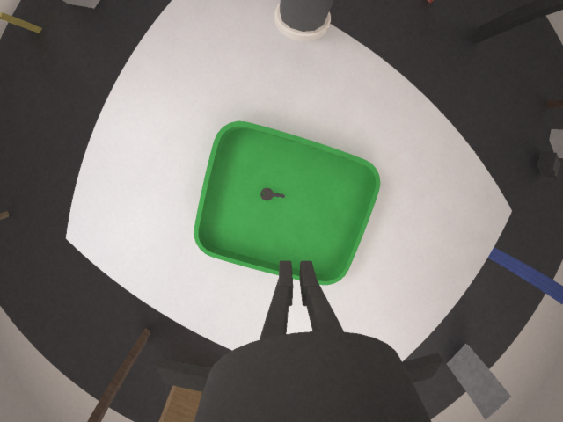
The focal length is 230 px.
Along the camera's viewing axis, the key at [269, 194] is 346 mm out.
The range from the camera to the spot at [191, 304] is 399 mm.
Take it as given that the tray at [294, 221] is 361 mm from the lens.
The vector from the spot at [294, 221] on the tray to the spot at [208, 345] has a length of 1648 mm.
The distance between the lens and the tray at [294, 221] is 361 mm.
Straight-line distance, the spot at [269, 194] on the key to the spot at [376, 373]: 313 mm.
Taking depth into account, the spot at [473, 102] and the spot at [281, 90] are 1731 mm apart.
